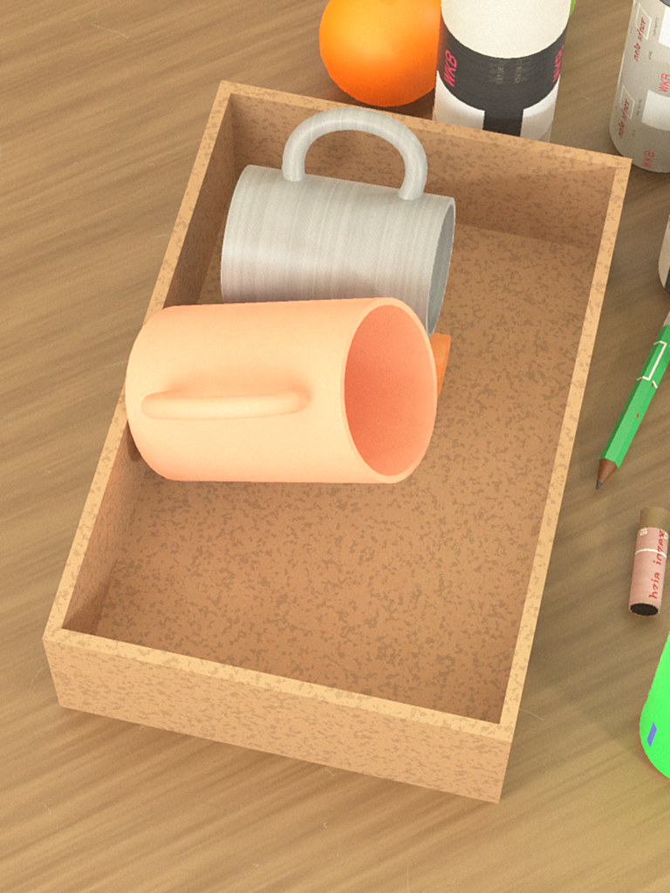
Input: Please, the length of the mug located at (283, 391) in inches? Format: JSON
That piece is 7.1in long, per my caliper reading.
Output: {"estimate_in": 7.1}
